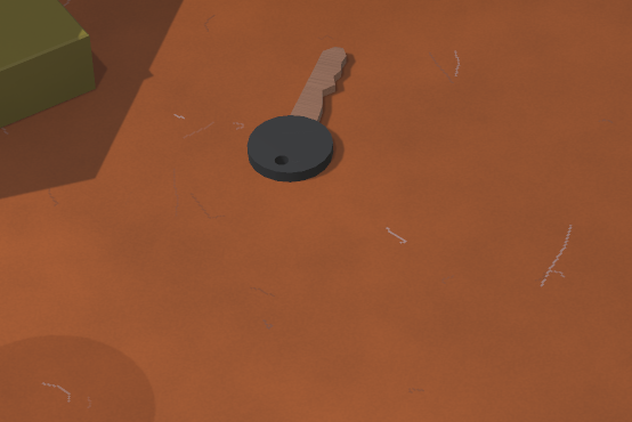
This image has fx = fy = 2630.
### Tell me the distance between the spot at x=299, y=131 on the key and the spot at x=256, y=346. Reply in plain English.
Just about 8.1cm.

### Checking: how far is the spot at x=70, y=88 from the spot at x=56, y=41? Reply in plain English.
Roughly 1.7cm.

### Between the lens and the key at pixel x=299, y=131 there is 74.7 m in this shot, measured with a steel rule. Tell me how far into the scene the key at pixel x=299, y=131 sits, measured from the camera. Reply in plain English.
About 74.7cm, going by the photo. Is 74.7 m a typo?

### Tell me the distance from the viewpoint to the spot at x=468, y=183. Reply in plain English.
73.5cm.

